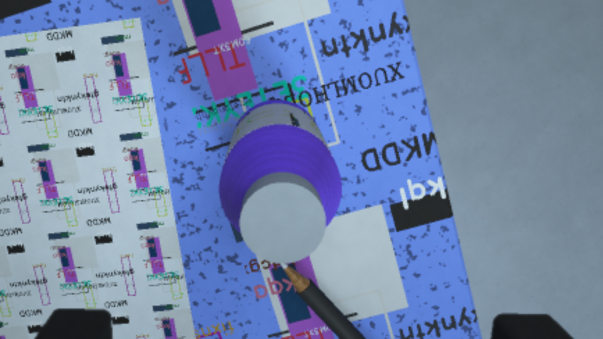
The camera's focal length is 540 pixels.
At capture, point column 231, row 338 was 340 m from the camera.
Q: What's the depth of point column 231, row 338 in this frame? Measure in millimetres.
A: Roughly 341 millimeters. The 340 m figure must have the wrong number or unit.
